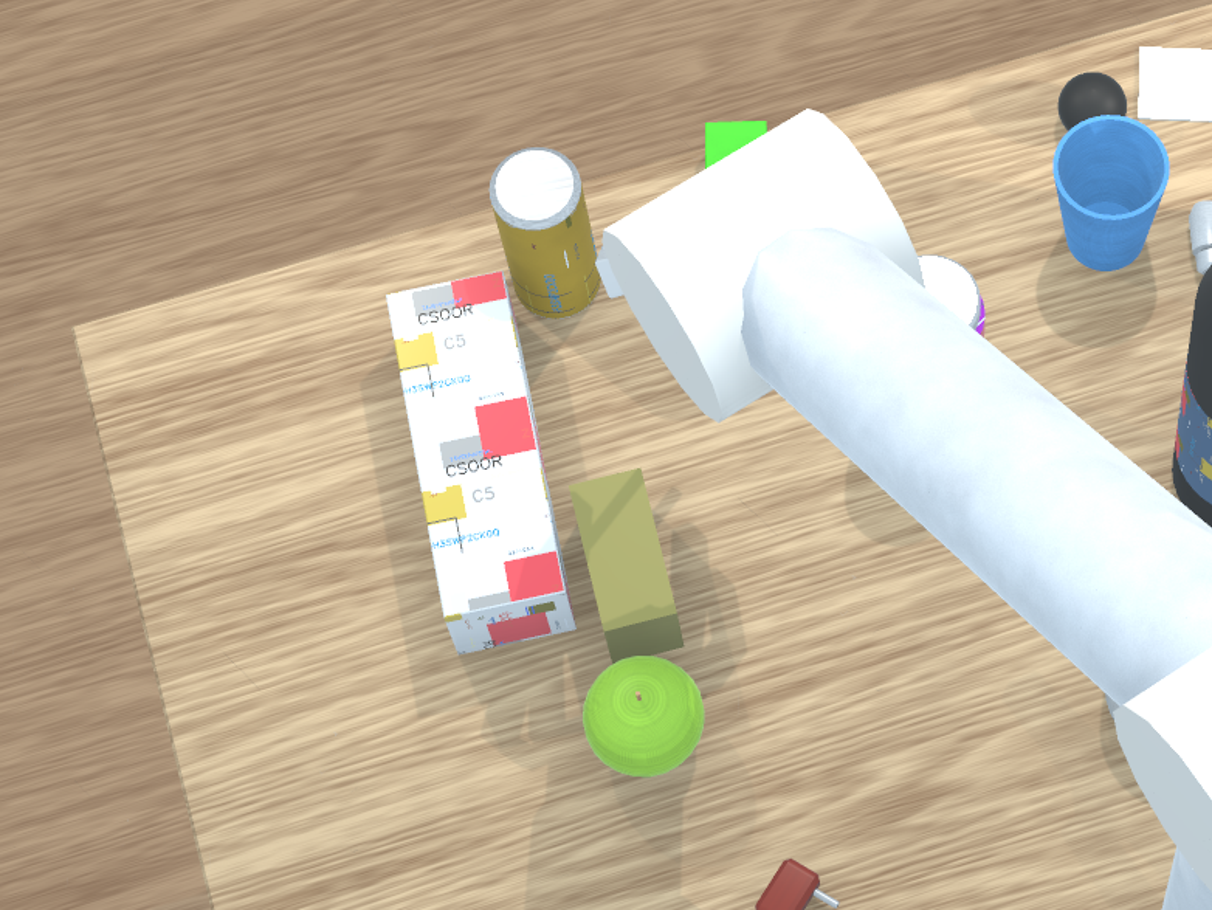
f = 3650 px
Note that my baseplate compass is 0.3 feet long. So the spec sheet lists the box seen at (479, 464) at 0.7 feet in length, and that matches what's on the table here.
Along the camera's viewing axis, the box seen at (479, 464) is 6.8 feet out.
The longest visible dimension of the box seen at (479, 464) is 0.7 feet.
